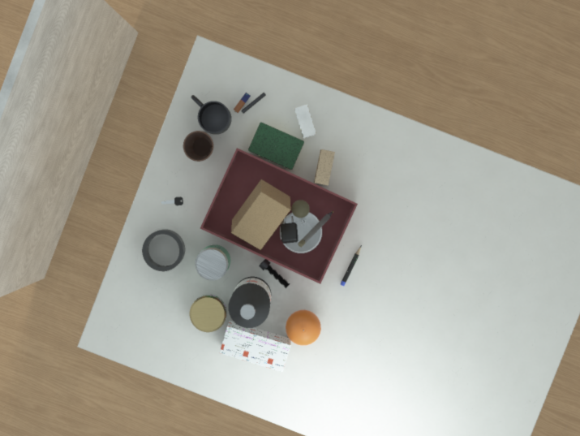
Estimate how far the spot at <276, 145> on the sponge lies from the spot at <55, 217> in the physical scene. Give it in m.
0.91 m.

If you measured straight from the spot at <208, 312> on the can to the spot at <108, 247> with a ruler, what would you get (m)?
0.89 m.

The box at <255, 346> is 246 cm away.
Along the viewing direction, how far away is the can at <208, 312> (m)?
2.52 m.

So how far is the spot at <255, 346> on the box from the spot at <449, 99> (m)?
1.21 m.

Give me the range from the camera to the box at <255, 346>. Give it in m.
2.46 m.

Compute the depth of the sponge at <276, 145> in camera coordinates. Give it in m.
2.52 m.

